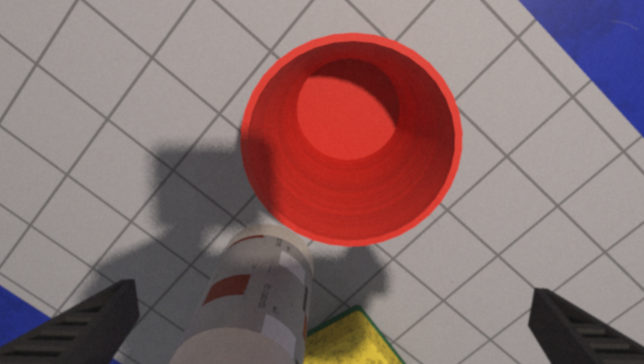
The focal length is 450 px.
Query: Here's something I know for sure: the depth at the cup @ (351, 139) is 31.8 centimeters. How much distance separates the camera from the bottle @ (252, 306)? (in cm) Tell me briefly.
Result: The distance from the camera to the bottle @ (252, 306) is 25.5 centimeters.
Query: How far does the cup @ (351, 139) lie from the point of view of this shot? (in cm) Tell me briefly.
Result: Relative to the camera, the cup @ (351, 139) sits at a depth of 31.8 centimeters.
